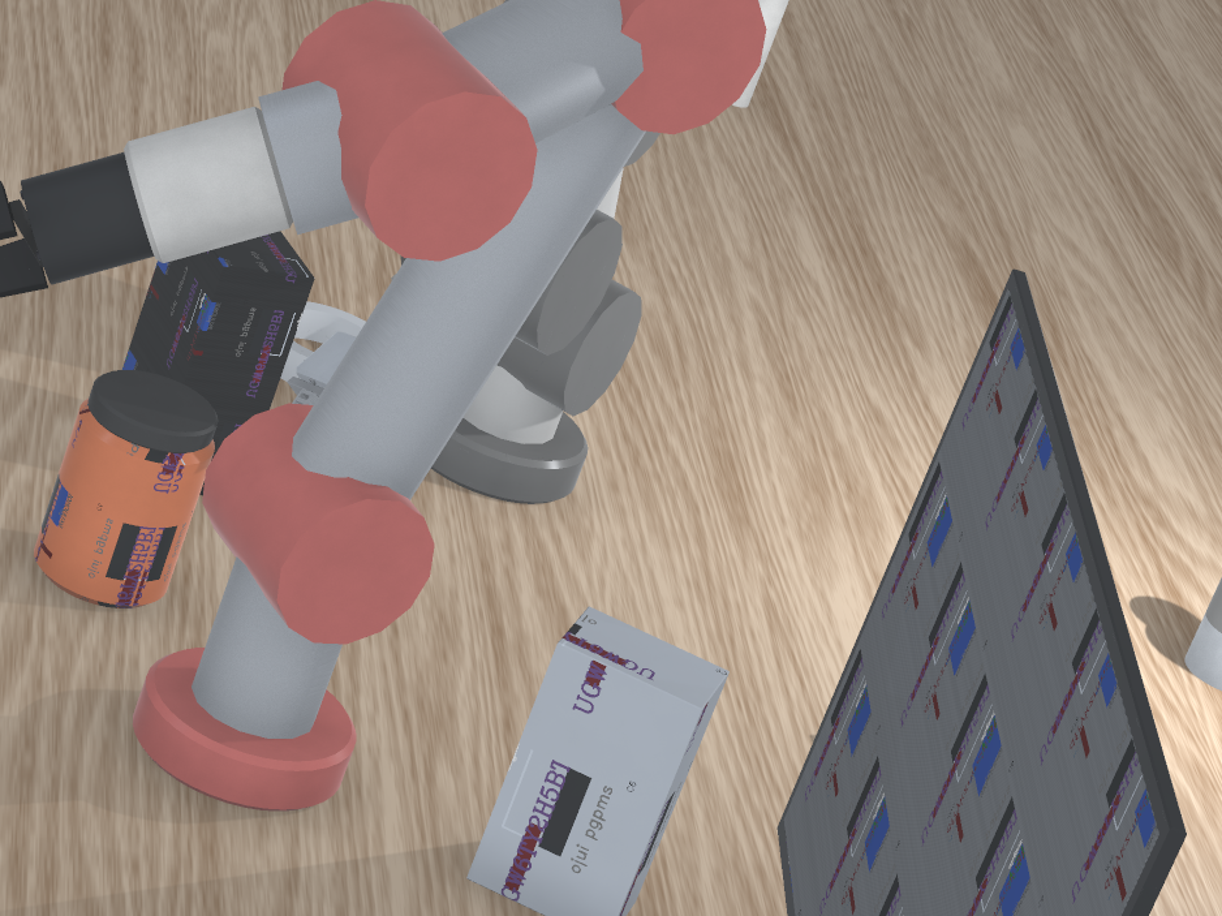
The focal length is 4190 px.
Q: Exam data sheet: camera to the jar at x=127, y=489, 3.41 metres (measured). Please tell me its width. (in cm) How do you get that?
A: Depth ≈ 341.0 cm (as stated)
Edges: (60, 467), (193, 511)
Apparent size = √((193 − 60)² + (511 − 467)²) = 140 px
Real size = depth × apparent size ÷ focal length = 341.0 × 140 ÷ 4190 = 11.4 cm
